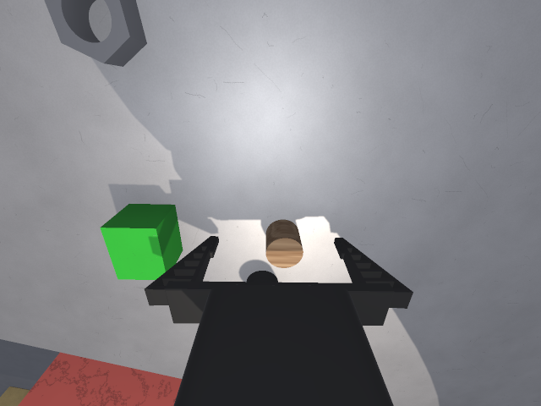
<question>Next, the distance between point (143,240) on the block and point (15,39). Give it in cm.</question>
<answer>12.2 centimetres.</answer>
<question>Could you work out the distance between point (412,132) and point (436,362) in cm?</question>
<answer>25.9 centimetres.</answer>
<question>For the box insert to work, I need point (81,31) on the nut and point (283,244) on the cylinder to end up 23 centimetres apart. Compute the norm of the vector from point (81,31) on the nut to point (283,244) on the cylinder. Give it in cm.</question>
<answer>15.1 centimetres.</answer>
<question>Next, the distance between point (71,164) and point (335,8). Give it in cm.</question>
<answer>17.9 centimetres.</answer>
